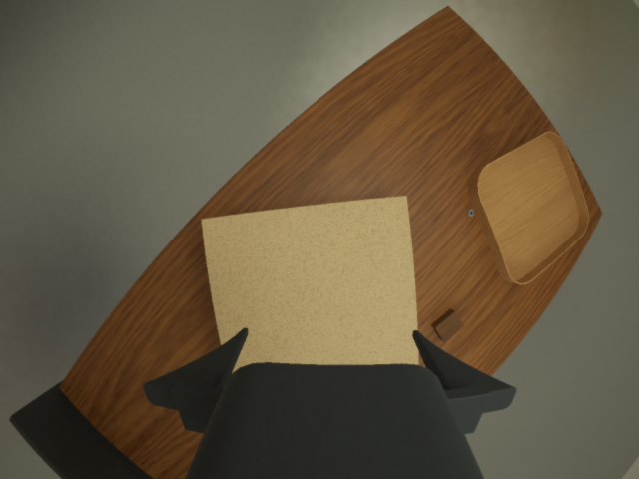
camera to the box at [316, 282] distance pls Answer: approx. 346 mm
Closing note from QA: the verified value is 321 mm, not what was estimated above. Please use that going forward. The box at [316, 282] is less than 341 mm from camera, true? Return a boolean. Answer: true
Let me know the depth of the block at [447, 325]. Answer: approx. 387 mm
